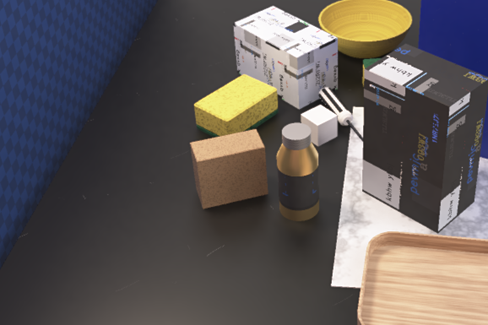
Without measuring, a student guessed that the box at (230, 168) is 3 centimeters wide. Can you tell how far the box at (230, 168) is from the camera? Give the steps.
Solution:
Physical size ≈ 7.8 cm
Opposite edges: (194, 176), (265, 161)
Size in pixels = sqrt((265 - 194)^2 + (176 - 161)^2) = 73 px
Focal length ≈ 800 px
Distance = focal length * physical size / size in pixels = 800 * 7.8 / 73 = 85.5 cm
